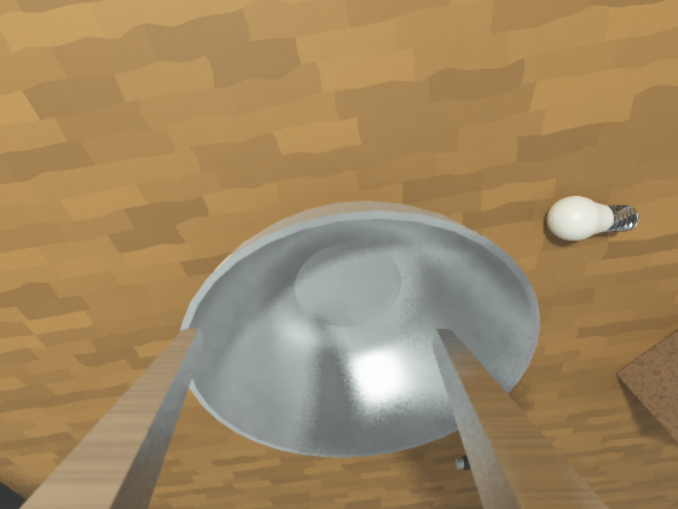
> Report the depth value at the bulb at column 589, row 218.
About 17 cm
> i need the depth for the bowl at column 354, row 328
About 22 cm
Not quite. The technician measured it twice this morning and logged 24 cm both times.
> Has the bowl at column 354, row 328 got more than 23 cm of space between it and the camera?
Yes
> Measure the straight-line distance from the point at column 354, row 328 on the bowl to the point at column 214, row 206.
About 13 cm
